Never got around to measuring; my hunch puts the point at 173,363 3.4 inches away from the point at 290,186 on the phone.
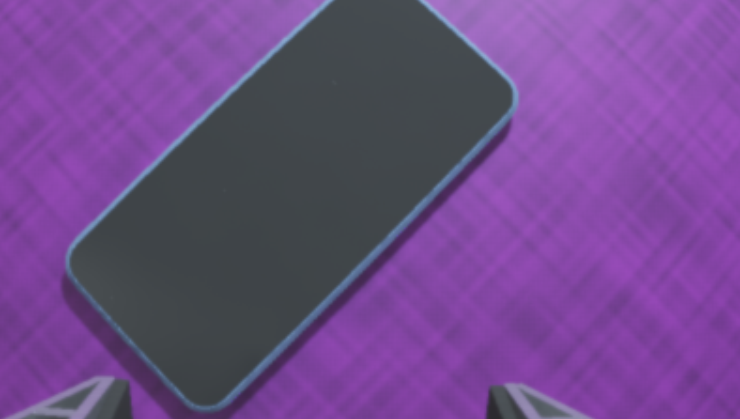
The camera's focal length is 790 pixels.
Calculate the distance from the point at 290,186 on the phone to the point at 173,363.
Roughly 2.7 inches.
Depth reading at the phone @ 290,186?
Close to 10.1 inches.
